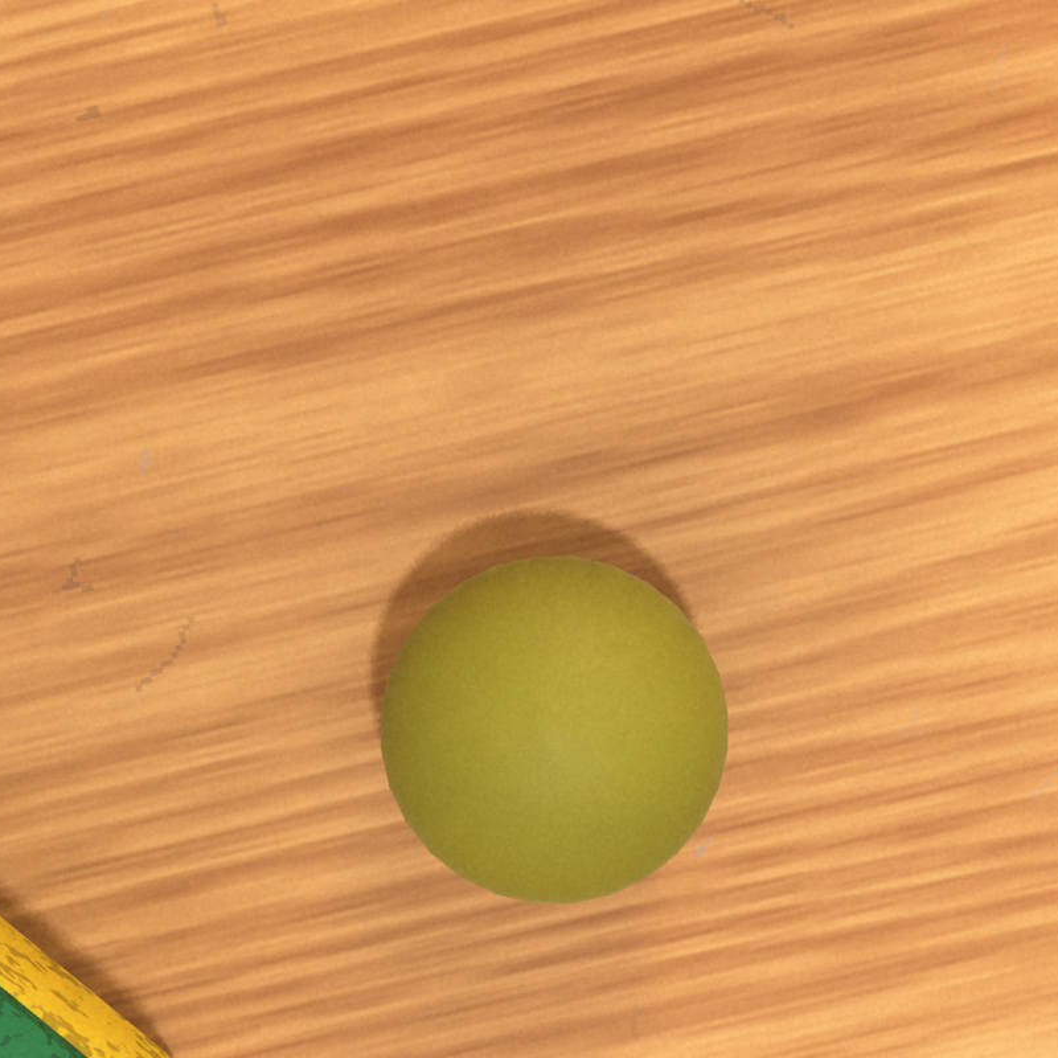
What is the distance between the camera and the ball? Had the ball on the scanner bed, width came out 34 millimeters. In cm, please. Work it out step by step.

Actual span ≈ 3.4 cm (given)
Opposite edges: (381, 729), (726, 729)
Span in pixels = 726 - 381 = 345 px
Focal length ≈ 3230 px
Depth = focal length × actual span / span in pixels = 3230 × 3.4 / 345 = 31.8 cm
